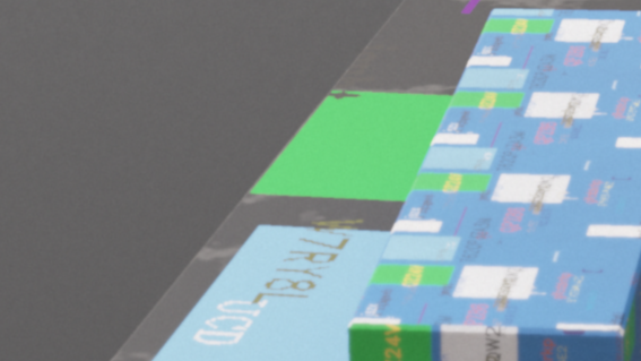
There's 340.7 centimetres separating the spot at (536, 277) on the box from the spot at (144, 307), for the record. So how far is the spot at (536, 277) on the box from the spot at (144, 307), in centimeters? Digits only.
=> 340.7
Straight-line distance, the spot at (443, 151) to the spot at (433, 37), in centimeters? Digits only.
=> 27.1
